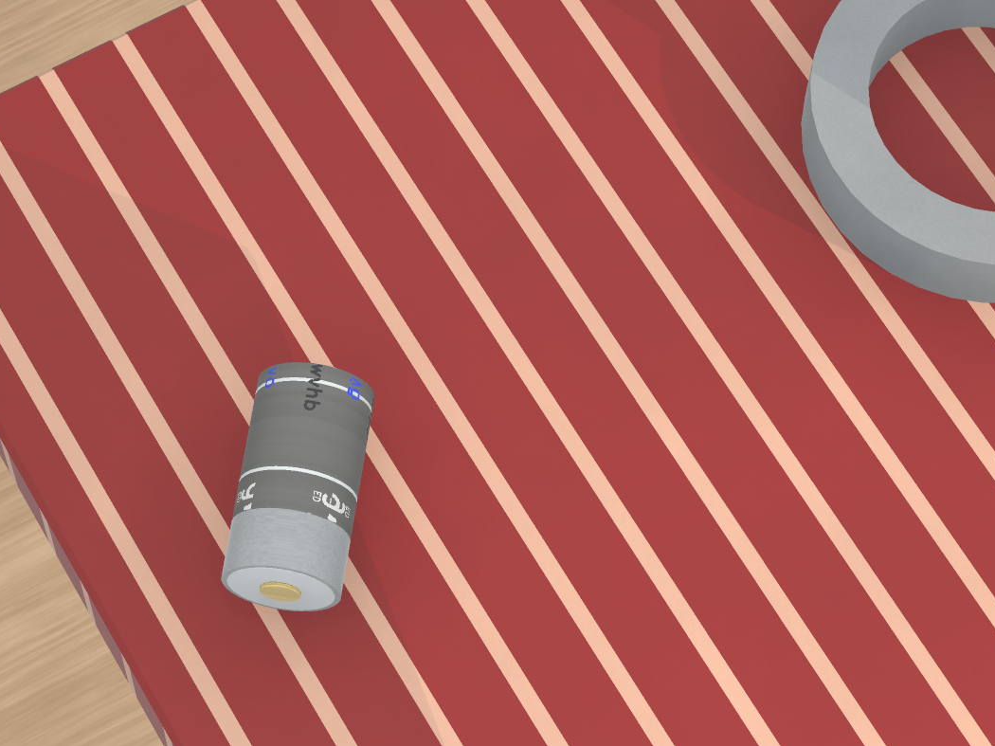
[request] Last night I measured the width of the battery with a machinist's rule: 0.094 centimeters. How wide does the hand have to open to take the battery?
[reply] About 3.3 centimeters, going by the photo. Is 0.094 centimeters a typo?
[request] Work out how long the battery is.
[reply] ~6.8 centimeters.
